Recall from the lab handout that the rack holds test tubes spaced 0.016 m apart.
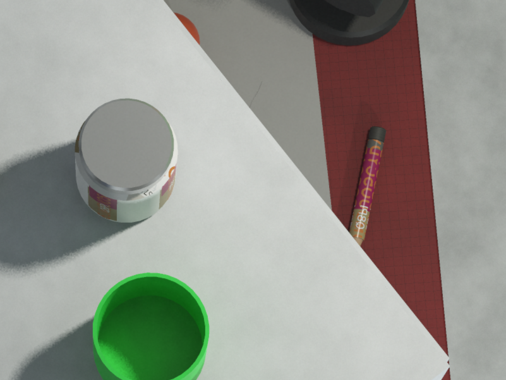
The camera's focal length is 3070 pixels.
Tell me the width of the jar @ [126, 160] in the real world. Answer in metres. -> 0.08 m
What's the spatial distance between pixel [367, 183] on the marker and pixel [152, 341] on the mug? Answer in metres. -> 0.57 m
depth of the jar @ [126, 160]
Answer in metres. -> 2.26 m
